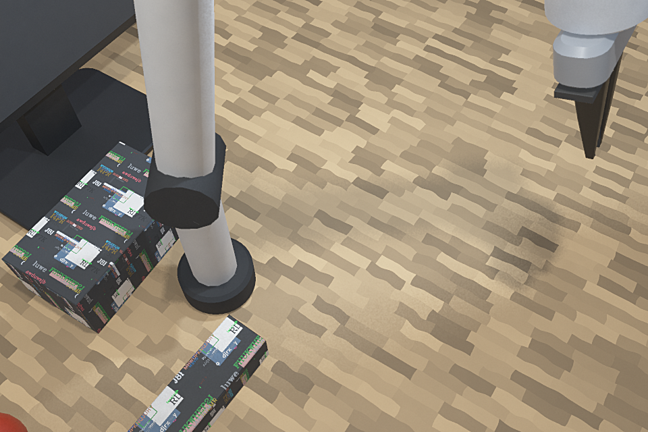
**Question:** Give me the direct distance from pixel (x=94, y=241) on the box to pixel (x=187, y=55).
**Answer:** 29.4 centimetres

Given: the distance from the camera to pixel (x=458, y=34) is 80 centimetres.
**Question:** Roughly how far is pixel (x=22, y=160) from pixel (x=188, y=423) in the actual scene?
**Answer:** 36.6 centimetres

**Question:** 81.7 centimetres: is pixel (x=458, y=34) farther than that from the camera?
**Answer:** No

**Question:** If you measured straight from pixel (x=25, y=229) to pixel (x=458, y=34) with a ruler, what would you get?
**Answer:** 57.1 centimetres

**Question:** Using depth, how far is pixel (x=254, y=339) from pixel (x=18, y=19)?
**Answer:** 36 centimetres

